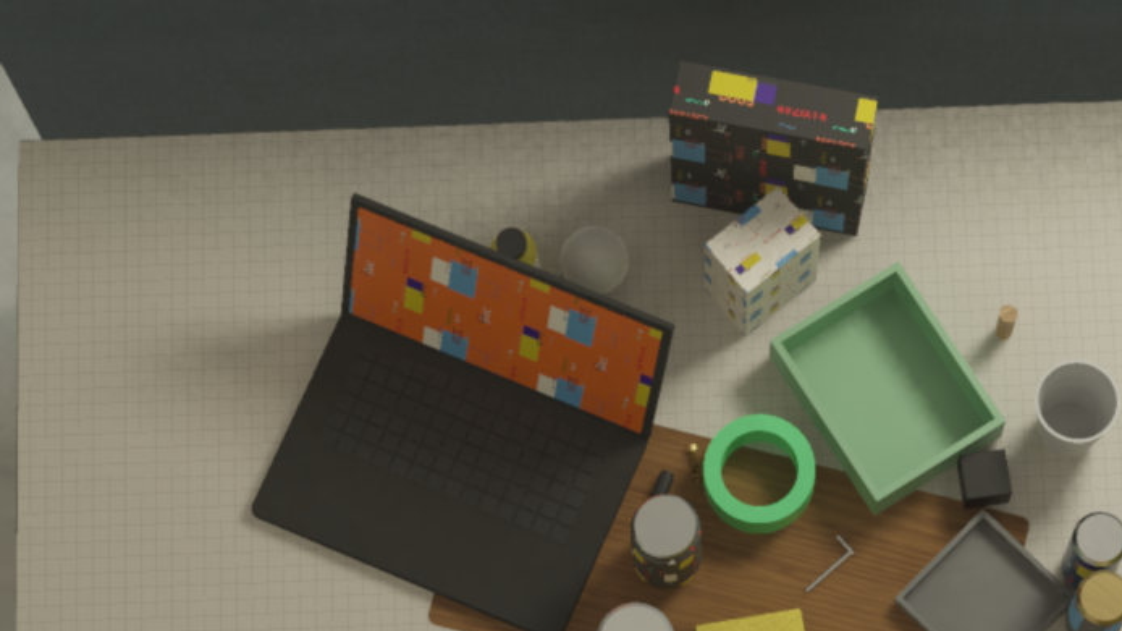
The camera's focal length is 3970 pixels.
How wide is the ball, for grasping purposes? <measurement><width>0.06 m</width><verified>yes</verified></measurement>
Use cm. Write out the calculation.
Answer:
True size = 6.0 cm (your figure)
Answer: 6.0 cm
